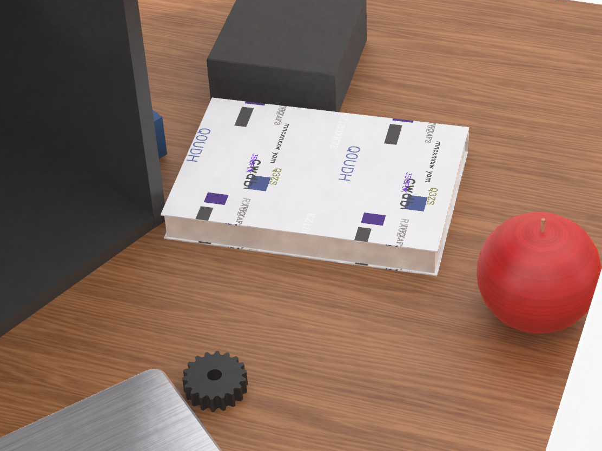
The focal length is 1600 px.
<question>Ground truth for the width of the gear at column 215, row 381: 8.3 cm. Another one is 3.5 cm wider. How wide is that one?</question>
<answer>That would be 11.8 cm.</answer>
